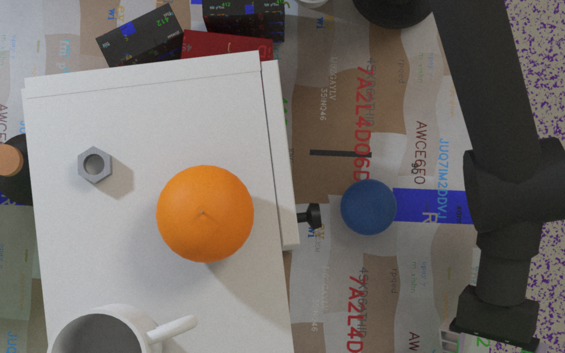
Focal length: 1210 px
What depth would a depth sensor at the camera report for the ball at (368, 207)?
138.8 cm.
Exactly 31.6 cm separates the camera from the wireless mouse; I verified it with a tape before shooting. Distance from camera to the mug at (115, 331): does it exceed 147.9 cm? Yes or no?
No.
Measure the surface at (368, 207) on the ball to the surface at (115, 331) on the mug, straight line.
50 cm.
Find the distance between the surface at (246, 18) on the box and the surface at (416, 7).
23.8 cm.
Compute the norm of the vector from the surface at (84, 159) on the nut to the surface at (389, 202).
52.7 cm.
